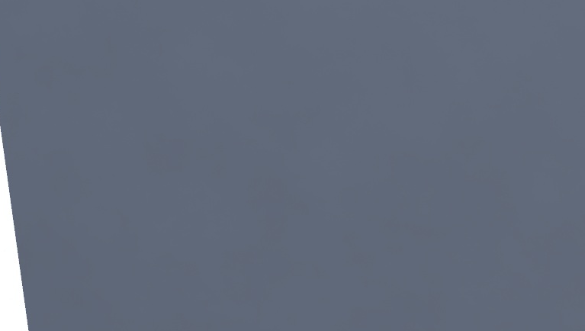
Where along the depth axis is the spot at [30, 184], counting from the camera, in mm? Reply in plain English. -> Estimated at 1355 mm.
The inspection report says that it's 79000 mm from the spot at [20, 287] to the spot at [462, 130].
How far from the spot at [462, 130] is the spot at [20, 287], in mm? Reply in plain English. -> 79000 mm can't be right. It looks like about 475 mm.
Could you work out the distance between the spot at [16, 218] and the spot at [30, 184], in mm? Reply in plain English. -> Close to 31 mm.
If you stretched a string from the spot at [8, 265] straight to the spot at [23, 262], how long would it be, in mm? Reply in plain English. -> Roughly 576 mm.
